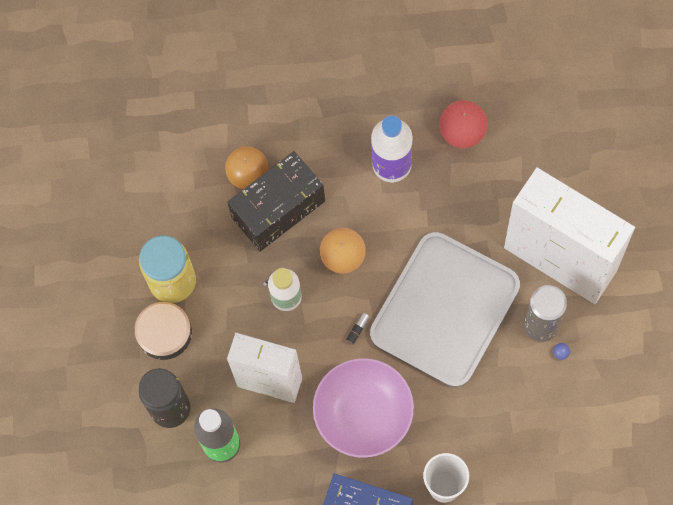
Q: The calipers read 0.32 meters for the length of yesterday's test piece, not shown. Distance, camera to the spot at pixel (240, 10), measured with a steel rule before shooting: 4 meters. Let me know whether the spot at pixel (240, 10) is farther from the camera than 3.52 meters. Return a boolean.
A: True
